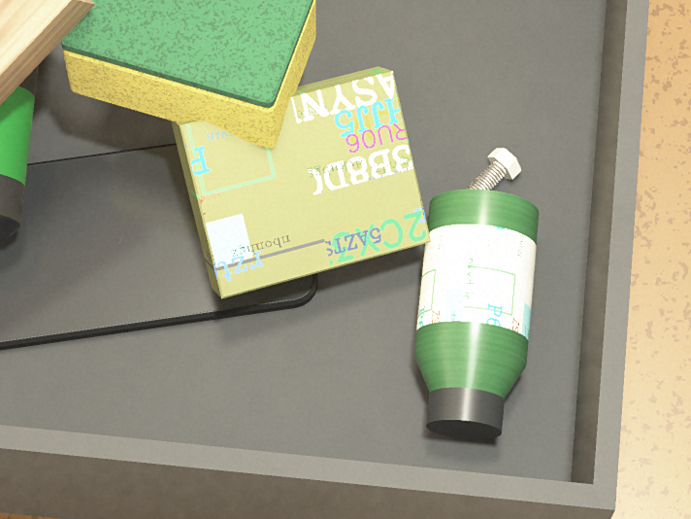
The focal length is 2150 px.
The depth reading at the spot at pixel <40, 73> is 92.4 cm.
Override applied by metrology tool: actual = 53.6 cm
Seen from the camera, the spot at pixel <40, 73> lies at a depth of 53.6 cm.
